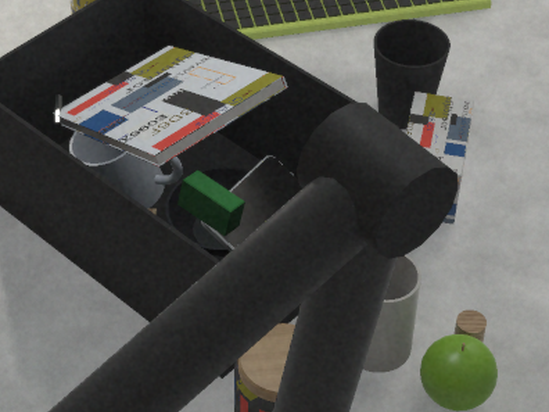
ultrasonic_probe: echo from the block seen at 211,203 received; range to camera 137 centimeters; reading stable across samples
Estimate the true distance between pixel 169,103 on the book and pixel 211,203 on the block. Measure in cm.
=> Around 11.3 centimeters
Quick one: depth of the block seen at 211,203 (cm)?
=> 137 centimeters
